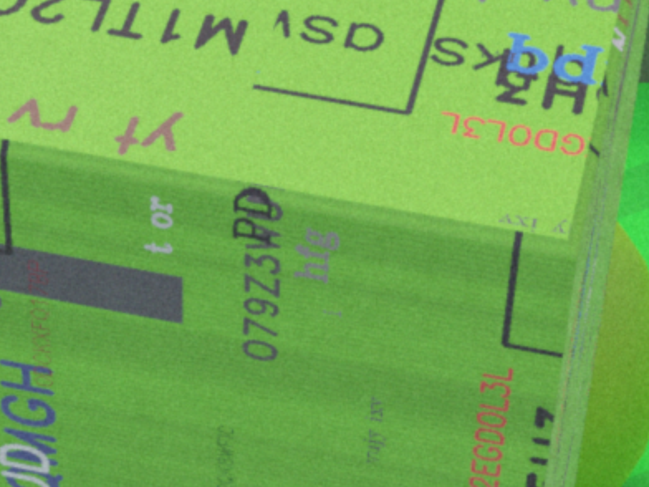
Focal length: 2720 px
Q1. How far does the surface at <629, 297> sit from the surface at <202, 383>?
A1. The distance is about 19.9 cm.

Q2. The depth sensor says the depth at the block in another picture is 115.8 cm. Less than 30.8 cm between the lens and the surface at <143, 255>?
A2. yes

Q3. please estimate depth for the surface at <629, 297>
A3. Depth: 38.2 cm.

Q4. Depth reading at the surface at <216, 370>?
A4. I'd estimate 18.8 cm.

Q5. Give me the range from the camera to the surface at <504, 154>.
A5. 17.9 cm or so.

